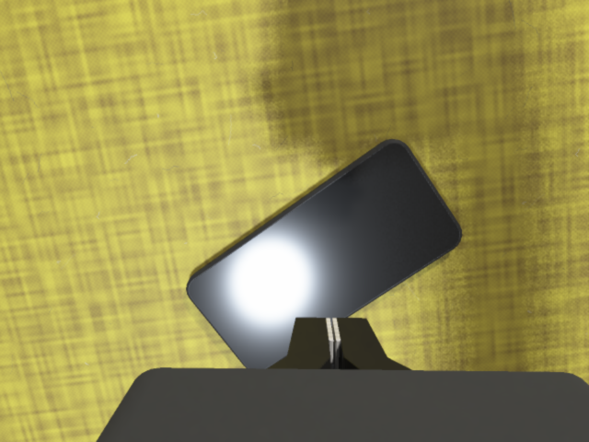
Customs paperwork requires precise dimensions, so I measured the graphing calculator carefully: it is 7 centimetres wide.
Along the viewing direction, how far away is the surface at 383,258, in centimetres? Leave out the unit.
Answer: 24.9
